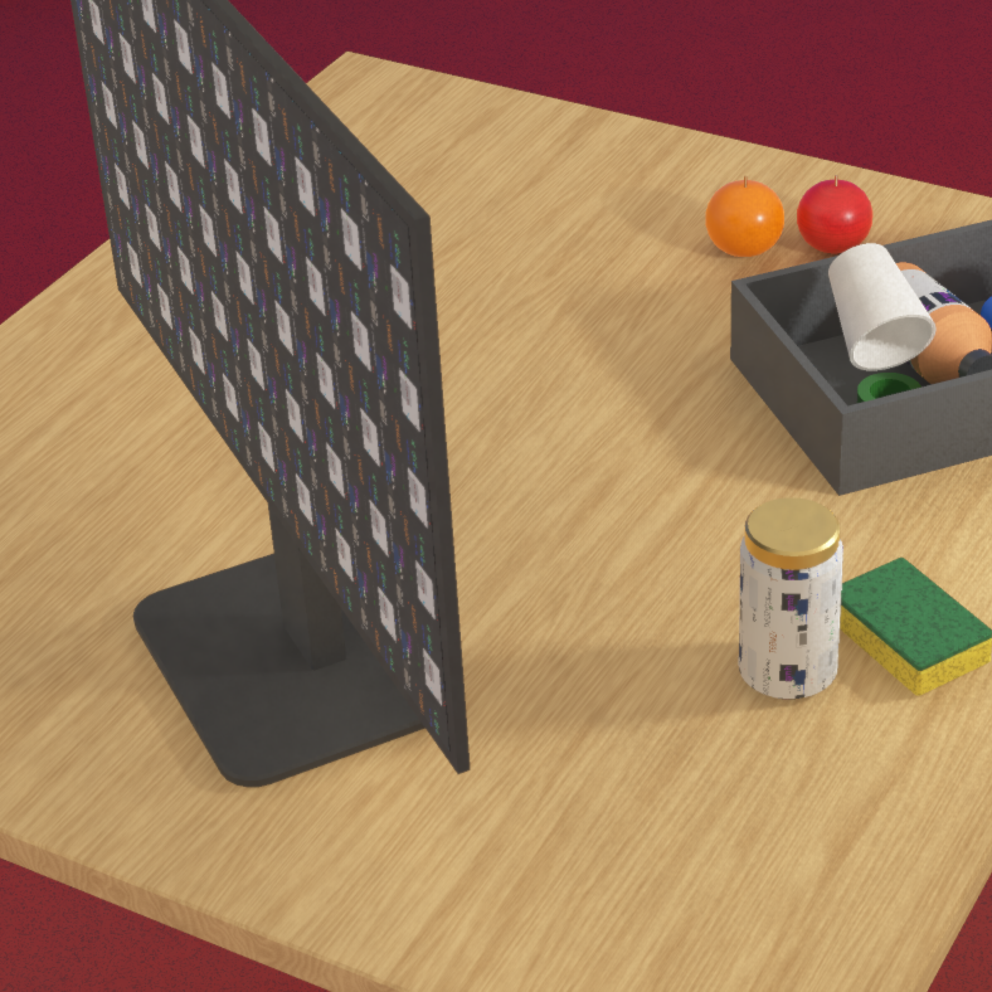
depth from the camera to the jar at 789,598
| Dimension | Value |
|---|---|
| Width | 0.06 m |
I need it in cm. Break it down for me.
Actual size ≈ 6.0 cm (given)
Edge pixels: (739, 597), (840, 599)
Size in pixels = √((840 - 739)² + (599 - 597)²) = 101 px
Focal length ≈ 2490 px
Depth = focal length · actual size / size in pixels = 2490 · 6.0 / 101 = 147.9 cm
